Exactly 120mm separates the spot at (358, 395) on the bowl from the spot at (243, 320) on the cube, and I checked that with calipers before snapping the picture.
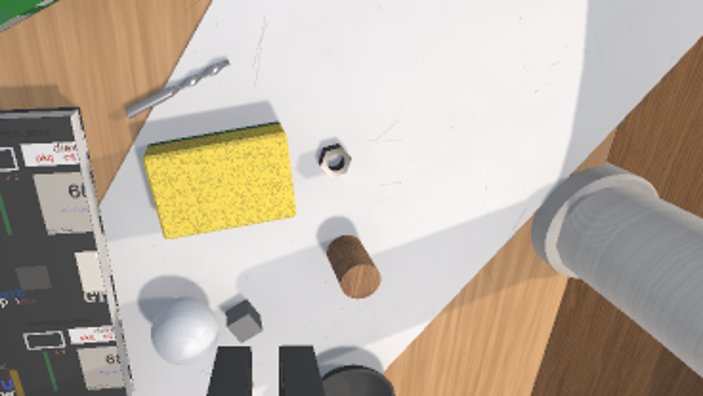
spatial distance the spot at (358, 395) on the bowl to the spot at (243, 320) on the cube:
120mm
